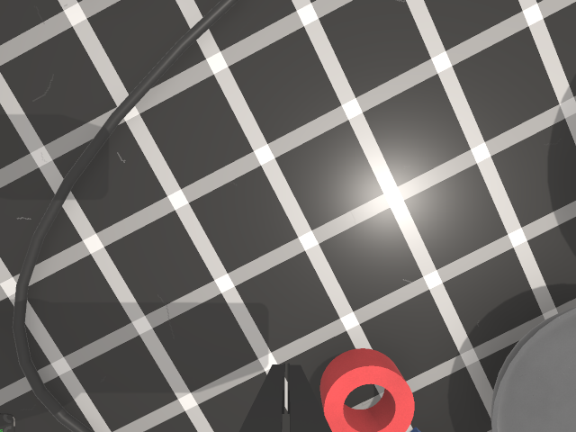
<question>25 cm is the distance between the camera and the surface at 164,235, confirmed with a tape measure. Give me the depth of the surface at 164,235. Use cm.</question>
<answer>25 cm</answer>
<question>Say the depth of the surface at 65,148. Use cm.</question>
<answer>24.1 cm</answer>
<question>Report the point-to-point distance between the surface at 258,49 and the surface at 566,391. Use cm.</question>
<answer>40.3 cm</answer>
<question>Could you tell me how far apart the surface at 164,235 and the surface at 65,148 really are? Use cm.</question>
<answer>10.6 cm</answer>
